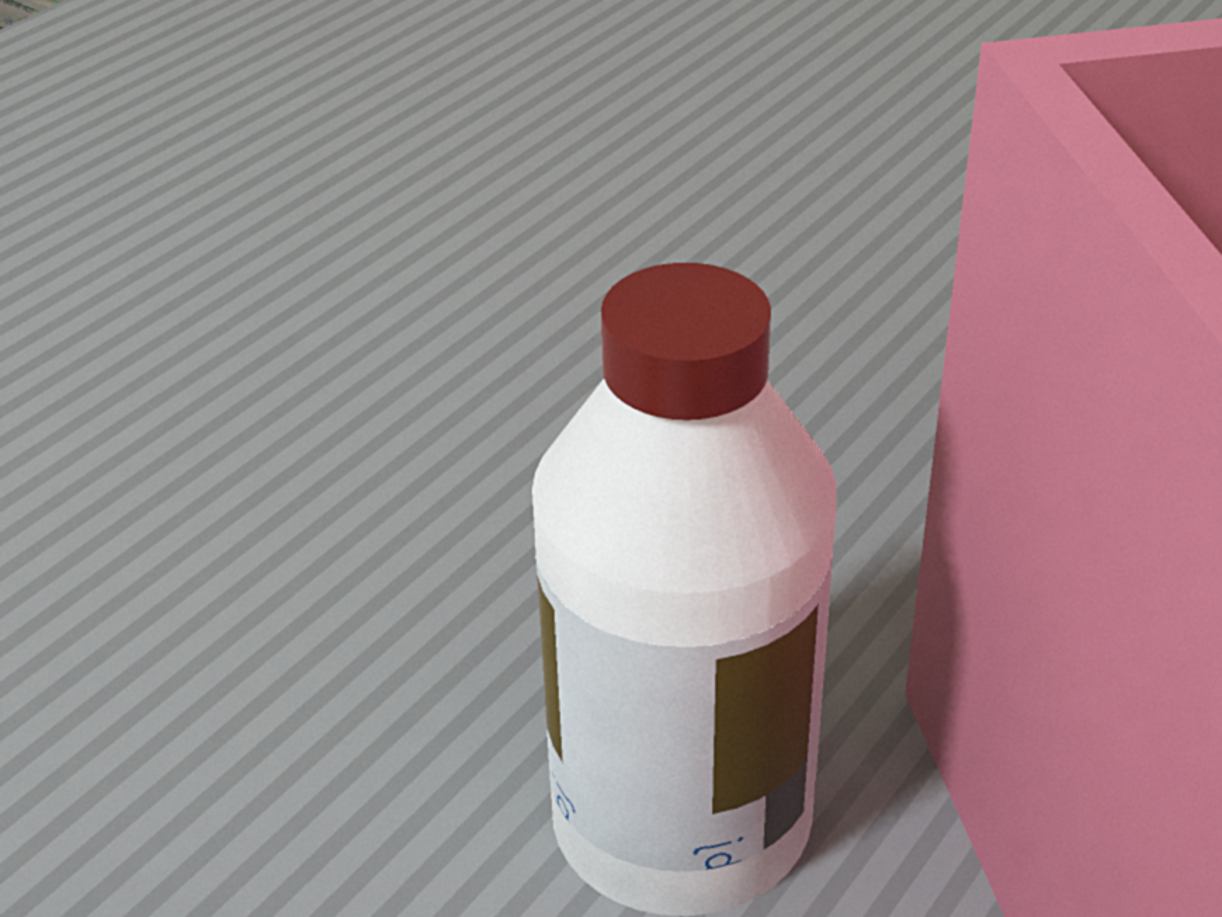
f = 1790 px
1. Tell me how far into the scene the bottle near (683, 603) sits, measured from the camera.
roughly 12.6 inches
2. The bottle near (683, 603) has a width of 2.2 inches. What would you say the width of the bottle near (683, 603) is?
2.2 inches
